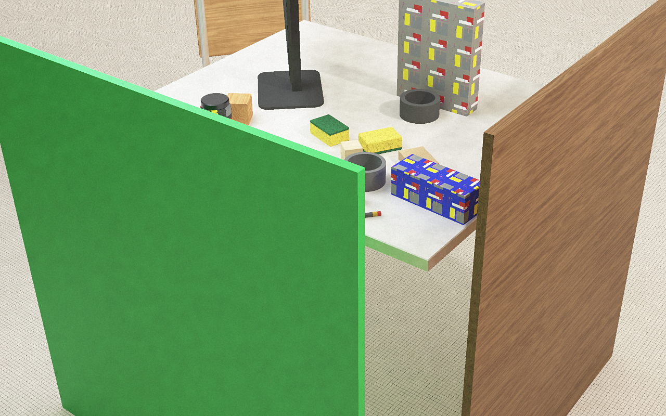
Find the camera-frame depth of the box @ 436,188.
1.92 meters
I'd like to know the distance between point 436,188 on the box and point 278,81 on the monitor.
0.74 meters
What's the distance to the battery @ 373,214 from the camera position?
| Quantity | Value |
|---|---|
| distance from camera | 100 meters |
About 1.94 meters, going by the photo. Is 100 meters a typo?
